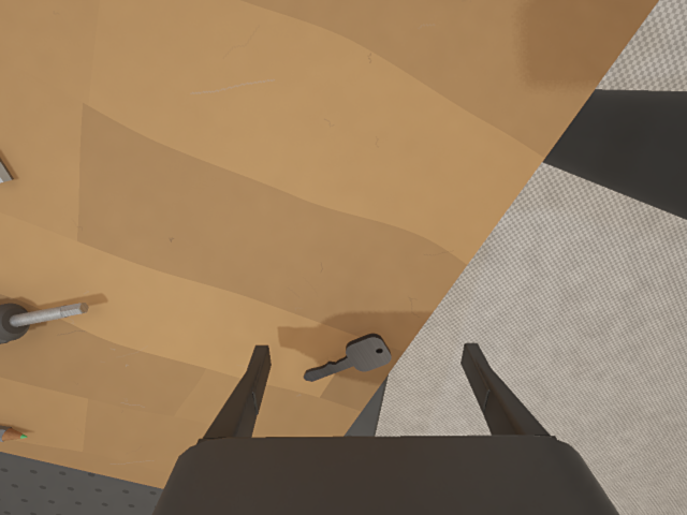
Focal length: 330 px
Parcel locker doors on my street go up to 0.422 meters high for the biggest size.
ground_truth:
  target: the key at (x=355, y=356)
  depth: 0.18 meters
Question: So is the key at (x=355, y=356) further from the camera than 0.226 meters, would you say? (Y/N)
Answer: N

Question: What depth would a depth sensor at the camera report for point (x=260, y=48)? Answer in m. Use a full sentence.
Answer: Relative to the camera, point (x=260, y=48) sits at a depth of 0.117 meters.

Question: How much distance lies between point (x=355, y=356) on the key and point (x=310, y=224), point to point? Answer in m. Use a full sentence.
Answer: Point (x=355, y=356) on the key and point (x=310, y=224) are 0.079 meters apart.

